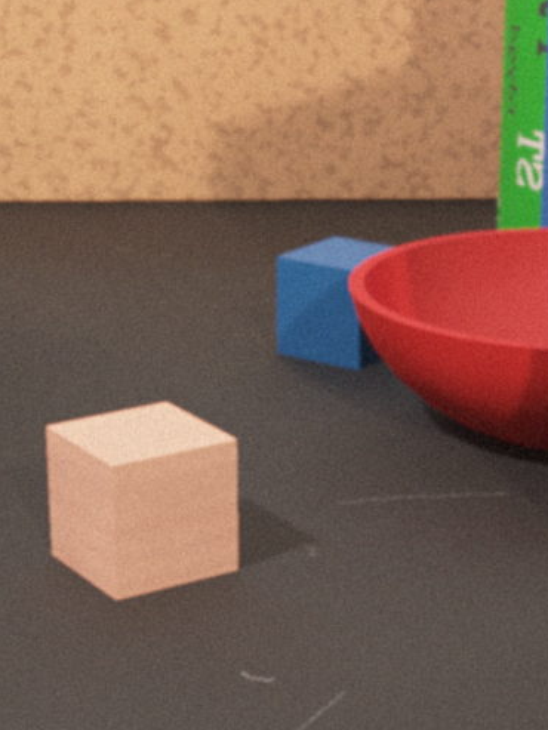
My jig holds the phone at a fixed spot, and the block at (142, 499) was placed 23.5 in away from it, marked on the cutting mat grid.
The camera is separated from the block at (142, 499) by 23.5 in.
